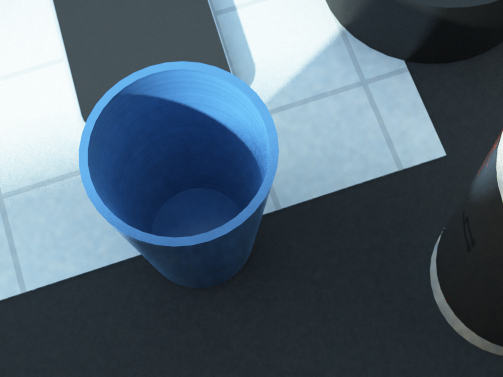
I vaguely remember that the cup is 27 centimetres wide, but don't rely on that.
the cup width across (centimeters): 7.3
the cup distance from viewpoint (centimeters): 36.9
